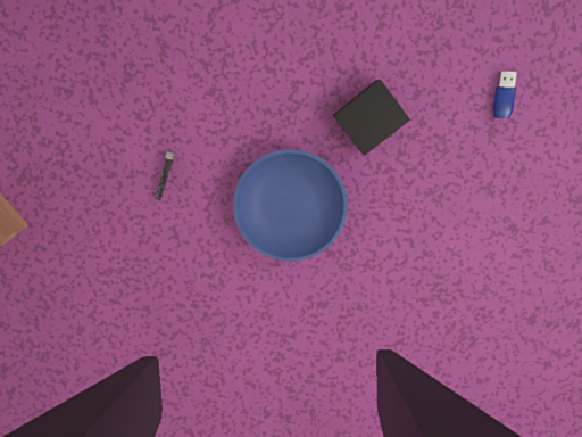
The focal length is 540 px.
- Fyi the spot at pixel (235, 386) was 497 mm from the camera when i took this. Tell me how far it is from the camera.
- 497 mm
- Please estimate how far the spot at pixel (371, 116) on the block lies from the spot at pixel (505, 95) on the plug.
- about 109 mm
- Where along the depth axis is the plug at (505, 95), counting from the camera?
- about 423 mm
